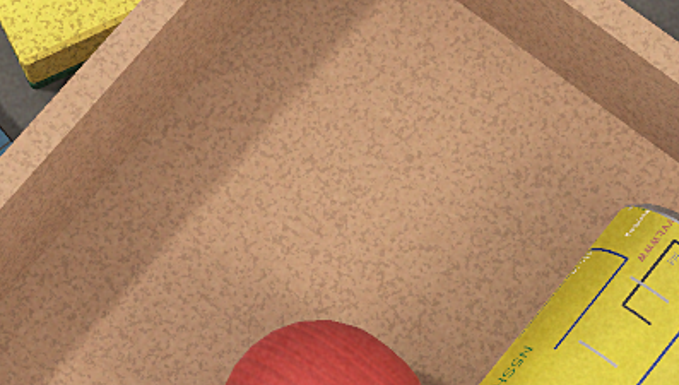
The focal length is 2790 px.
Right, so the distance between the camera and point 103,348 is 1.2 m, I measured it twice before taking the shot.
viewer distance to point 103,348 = 1.2 m
